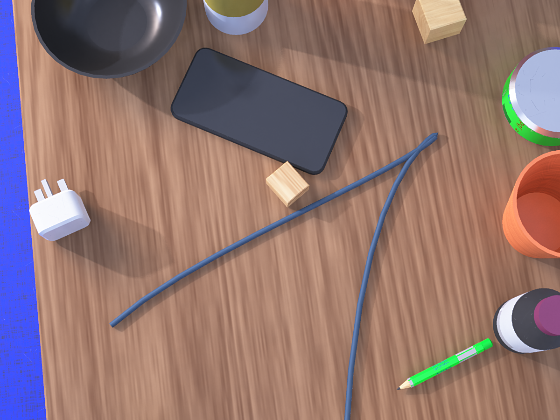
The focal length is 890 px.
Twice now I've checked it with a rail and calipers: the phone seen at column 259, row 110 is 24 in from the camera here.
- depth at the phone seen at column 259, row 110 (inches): 24
